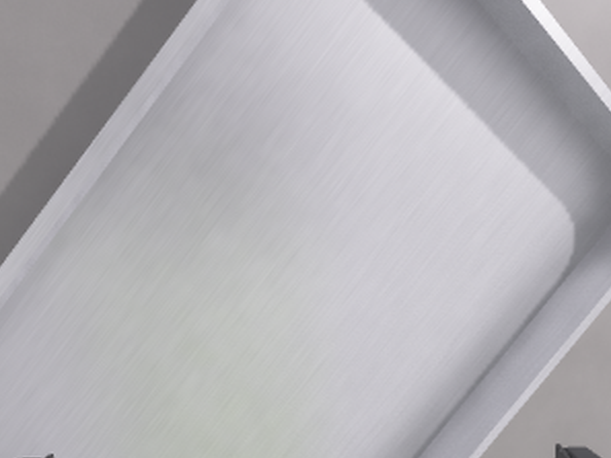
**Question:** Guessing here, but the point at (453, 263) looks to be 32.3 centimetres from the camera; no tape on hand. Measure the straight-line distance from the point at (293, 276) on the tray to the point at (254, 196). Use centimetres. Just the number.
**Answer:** 3.6

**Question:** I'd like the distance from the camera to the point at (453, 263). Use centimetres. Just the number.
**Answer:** 22.3

